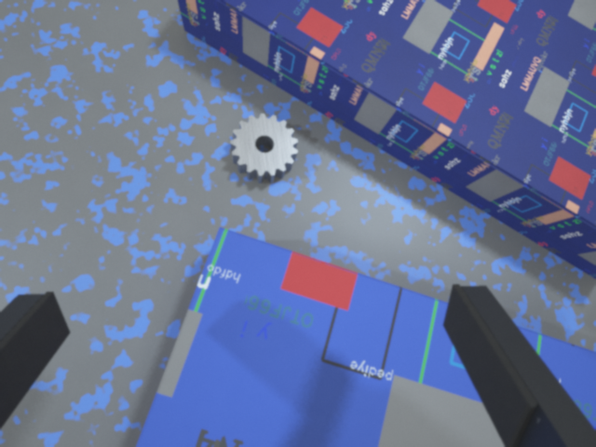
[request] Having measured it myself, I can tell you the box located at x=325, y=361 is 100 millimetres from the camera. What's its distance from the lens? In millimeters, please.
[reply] 100
